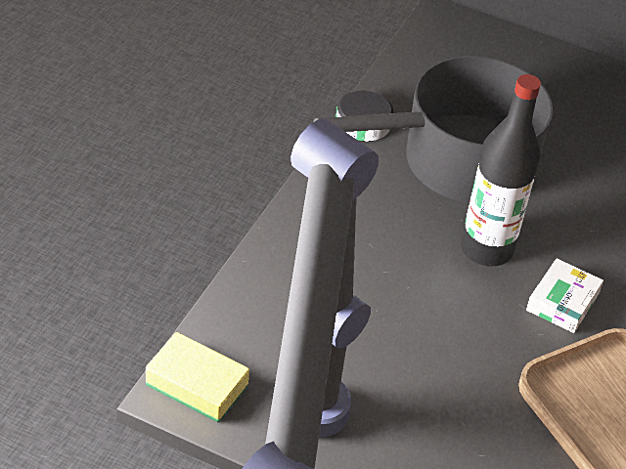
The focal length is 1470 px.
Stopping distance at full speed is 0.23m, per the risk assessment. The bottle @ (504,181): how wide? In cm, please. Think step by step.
Depth ≈ 194.4 cm
Edge pixels: (479, 163), (534, 177)
Apparent size = √((534 − 479)² + (177 − 163)²) = 57 px
True size = depth × apparent size / focal length = 194.4 × 57 / 1470 = 7.5 cm
